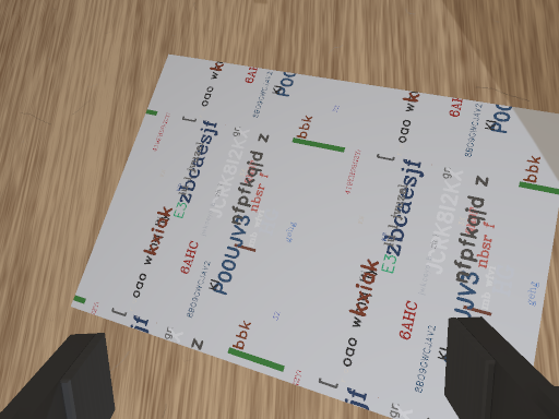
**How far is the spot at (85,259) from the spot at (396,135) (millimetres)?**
241 millimetres

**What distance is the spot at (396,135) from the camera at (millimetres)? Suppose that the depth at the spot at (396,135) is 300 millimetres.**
300 millimetres

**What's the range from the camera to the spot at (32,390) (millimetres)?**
86 millimetres

